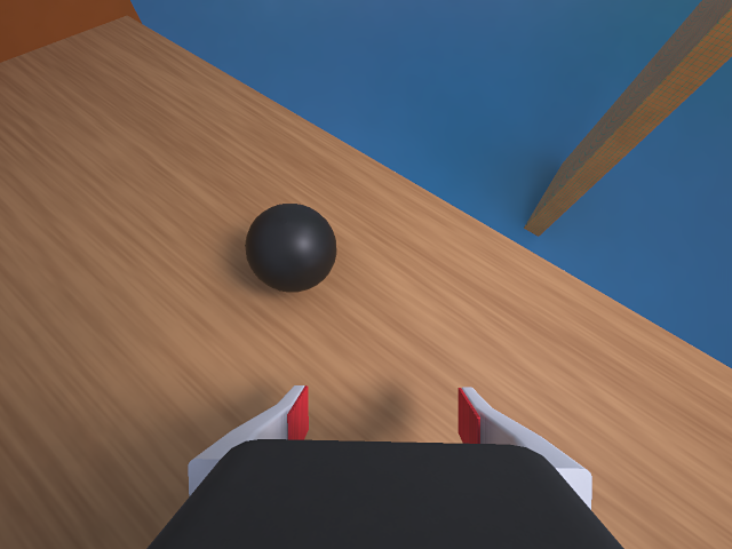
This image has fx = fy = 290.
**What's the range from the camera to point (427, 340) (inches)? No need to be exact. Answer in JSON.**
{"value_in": 8}

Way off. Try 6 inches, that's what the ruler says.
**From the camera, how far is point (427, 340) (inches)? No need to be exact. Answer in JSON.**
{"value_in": 6}

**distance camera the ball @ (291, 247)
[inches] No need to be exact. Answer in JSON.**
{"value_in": 5}

